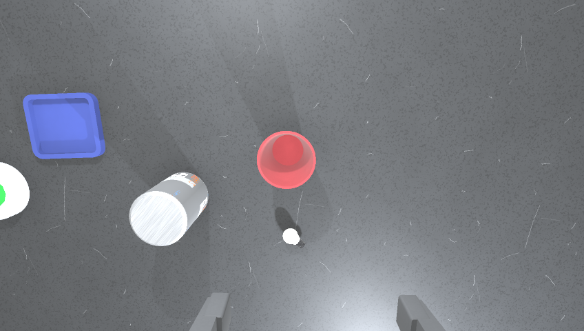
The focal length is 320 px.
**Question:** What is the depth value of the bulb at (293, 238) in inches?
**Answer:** The z-distance from the camera to the bulb at (293, 238) is 19.9 inches.

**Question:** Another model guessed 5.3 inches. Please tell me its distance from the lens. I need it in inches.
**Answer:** The depth of the bulb at (293, 238) is 19.9 inches.

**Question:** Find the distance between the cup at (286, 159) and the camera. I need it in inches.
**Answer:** The cup at (286, 159) has a depth from the camera of 19.6 inches.

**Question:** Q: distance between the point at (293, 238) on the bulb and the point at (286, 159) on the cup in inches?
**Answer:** Taking depth into account, the point at (293, 238) on the bulb and the point at (286, 159) on the cup are 4.8 inches apart.

